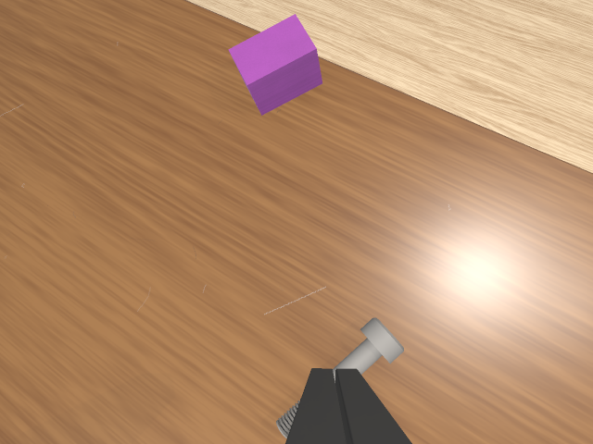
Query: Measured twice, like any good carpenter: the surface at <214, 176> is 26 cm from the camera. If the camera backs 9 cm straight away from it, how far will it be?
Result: That comes to 35 cm.
